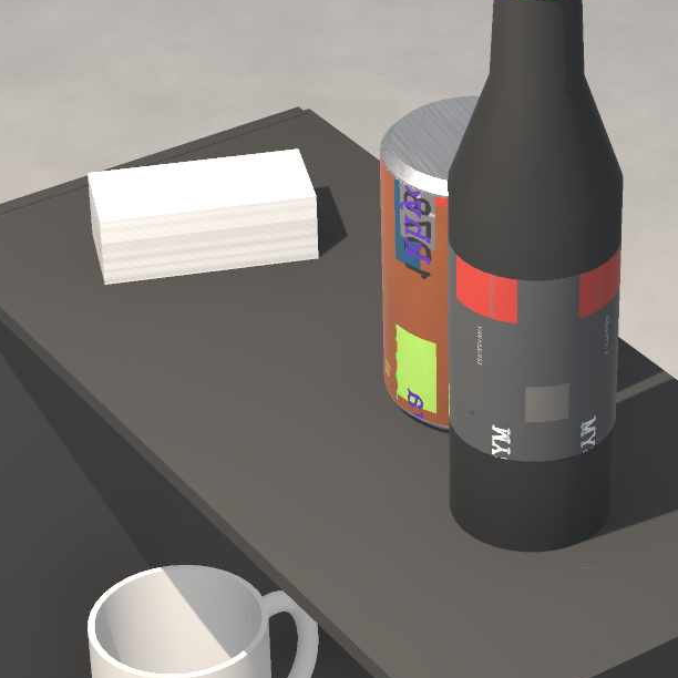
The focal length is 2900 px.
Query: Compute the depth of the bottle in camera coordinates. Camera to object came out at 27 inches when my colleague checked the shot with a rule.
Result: 27 inches.
